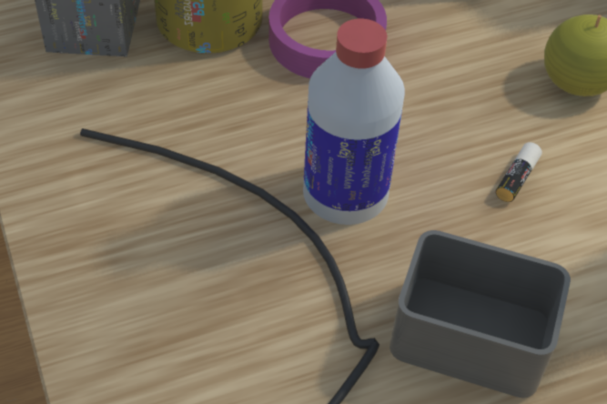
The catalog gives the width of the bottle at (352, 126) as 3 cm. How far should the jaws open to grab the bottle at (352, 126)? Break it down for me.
Physical size = 3.0 cm (as stated)
There's nothing to calculate: the width is 3.0 cm.
